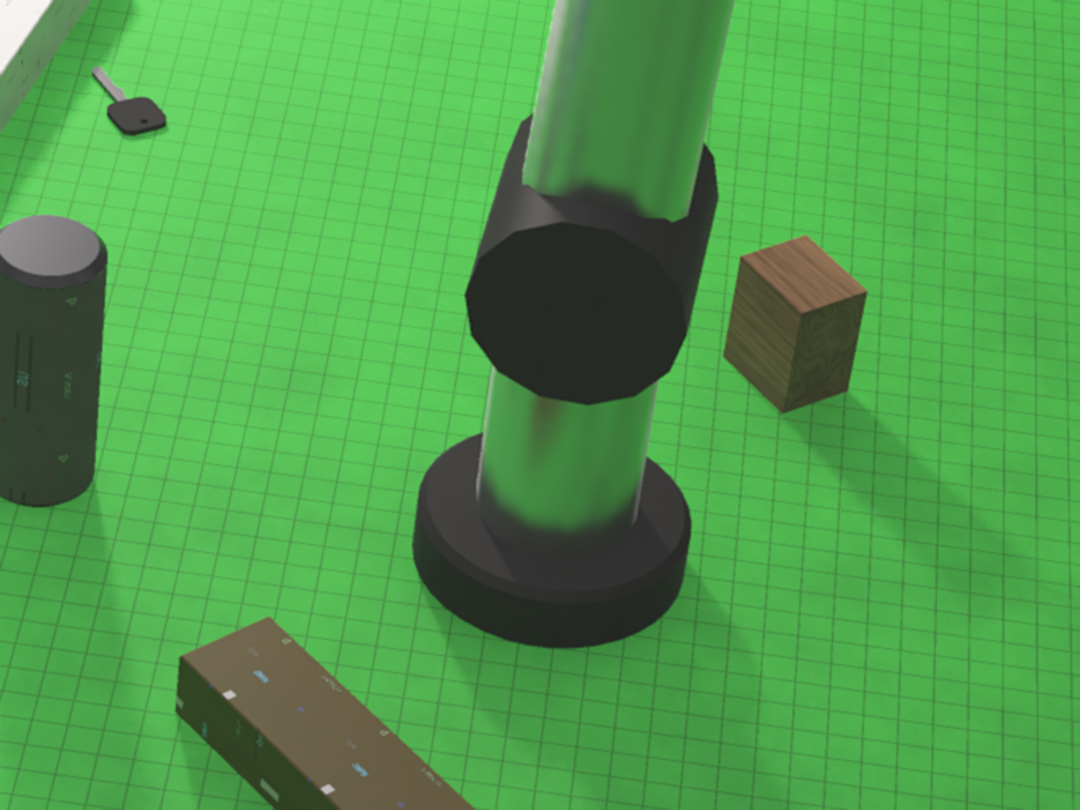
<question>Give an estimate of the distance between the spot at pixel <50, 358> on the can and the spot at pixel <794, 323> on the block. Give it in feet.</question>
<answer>Around 1.2 ft.</answer>
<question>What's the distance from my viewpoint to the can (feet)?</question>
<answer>Around 6.4 ft.</answer>
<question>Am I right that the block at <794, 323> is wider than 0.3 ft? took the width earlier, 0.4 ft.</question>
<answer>Yes.</answer>
